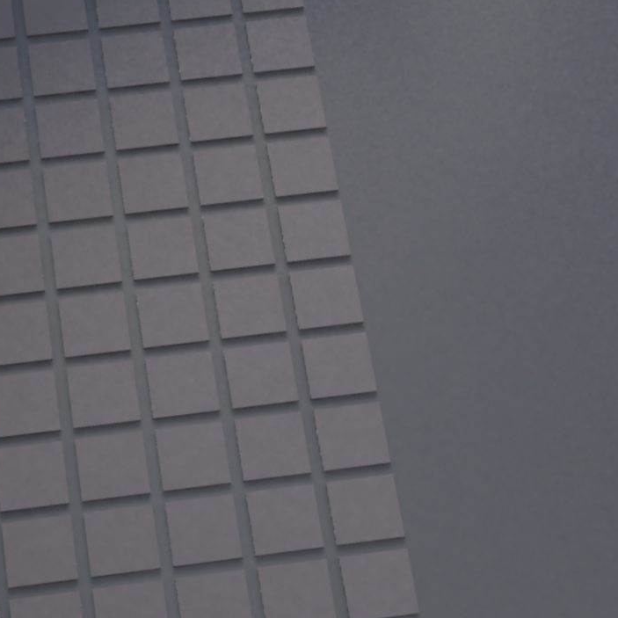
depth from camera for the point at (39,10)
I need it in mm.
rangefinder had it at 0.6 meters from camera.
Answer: 600 millimeters
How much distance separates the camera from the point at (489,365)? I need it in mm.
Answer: 557 millimeters
